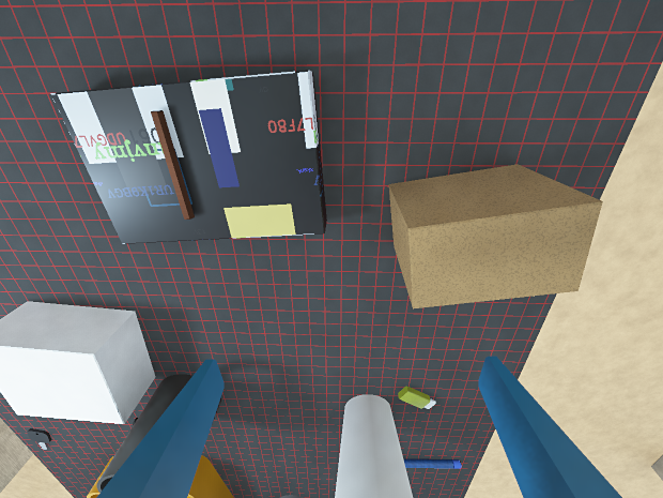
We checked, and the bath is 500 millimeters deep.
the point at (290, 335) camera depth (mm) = 292
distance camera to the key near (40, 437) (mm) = 401
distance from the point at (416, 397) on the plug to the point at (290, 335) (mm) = 157
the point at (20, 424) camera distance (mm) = 393
